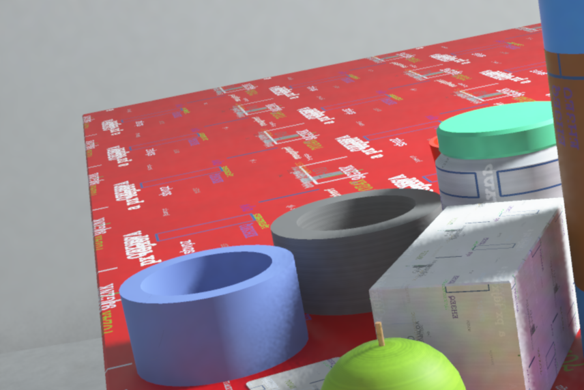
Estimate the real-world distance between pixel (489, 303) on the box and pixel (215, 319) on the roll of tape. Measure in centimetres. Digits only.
18.3
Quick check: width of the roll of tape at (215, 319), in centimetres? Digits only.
9.7
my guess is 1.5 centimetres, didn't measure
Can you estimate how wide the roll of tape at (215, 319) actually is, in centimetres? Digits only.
9.7
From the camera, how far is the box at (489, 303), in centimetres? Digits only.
56
